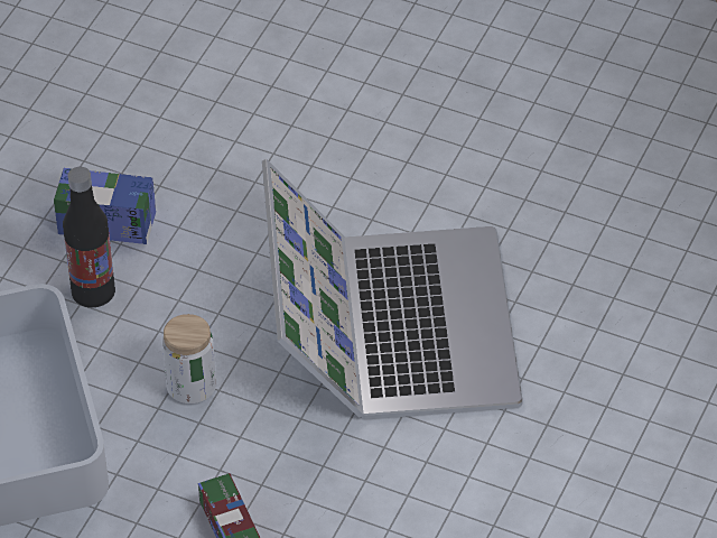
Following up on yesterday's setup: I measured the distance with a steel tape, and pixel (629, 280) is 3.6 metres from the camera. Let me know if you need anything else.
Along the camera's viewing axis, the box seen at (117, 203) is 3.6 metres out.
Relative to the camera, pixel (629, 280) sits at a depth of 3.6 metres.
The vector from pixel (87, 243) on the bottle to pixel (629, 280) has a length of 0.6 metres.
